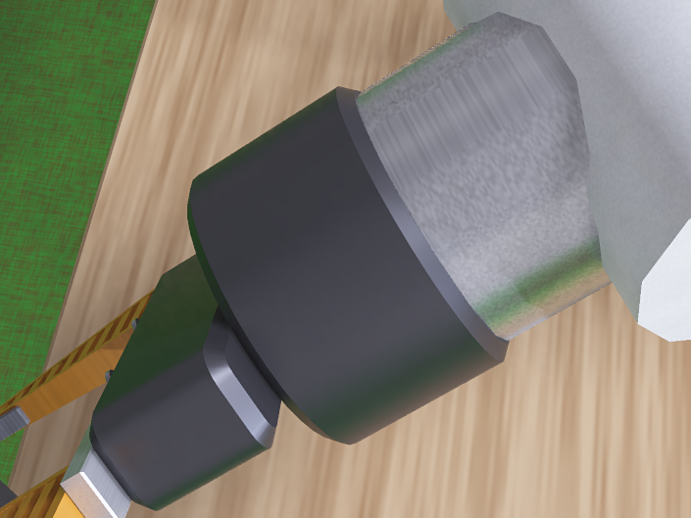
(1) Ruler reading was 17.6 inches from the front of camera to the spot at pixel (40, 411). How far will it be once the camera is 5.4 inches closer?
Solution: 12.2 inches.
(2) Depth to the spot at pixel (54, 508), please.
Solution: 12.3 inches.
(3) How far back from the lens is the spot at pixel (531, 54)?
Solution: 12.9 inches.
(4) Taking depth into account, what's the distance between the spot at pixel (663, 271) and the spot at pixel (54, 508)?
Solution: 6.1 inches.
